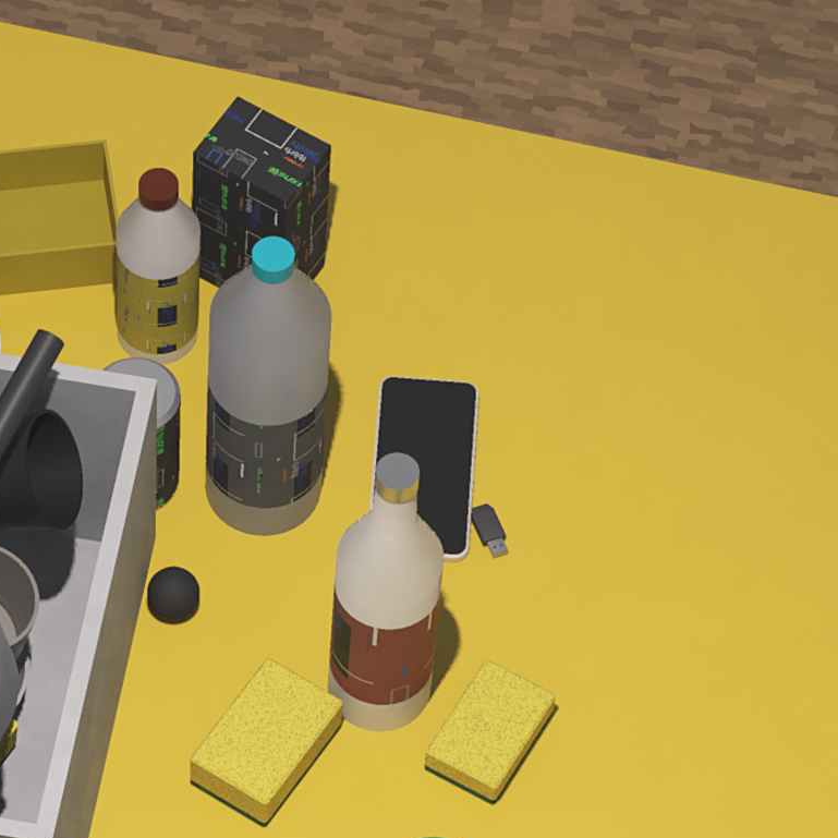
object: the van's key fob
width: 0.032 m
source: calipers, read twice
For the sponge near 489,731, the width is 0.06 m.
